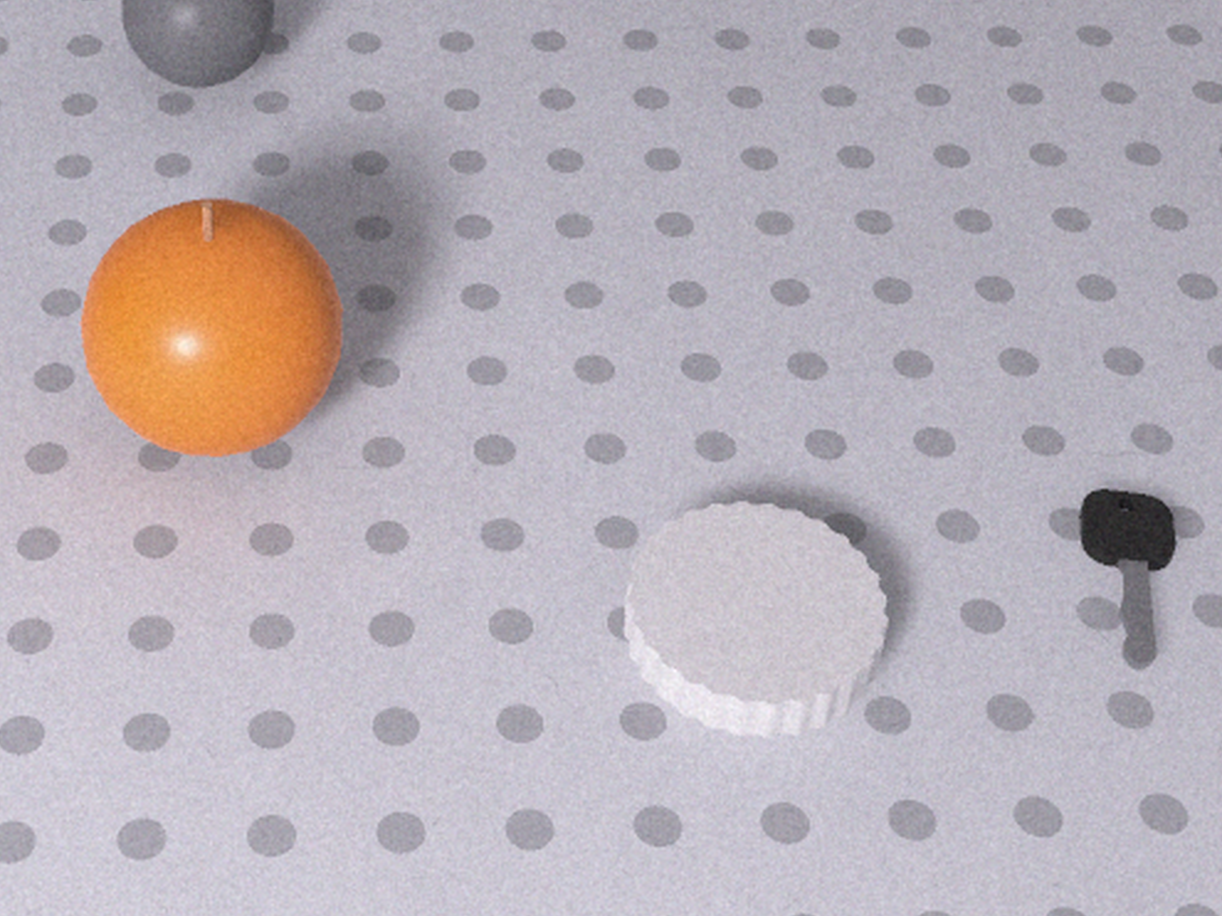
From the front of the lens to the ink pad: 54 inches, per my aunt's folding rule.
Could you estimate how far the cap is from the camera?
About 21.4 inches.
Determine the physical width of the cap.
About 2.3 inches.
